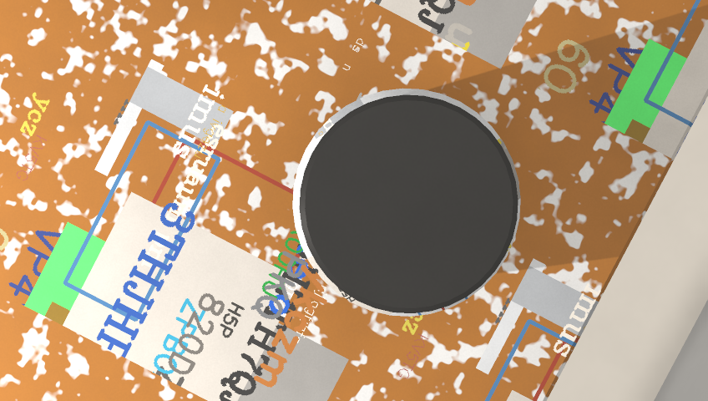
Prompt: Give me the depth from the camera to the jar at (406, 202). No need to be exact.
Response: It's about 43 centimetres away.

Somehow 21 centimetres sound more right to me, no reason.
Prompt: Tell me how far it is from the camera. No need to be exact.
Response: I'd say 43 centimetres.

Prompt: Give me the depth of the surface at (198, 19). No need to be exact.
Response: Its depth is about 55 centimetres.

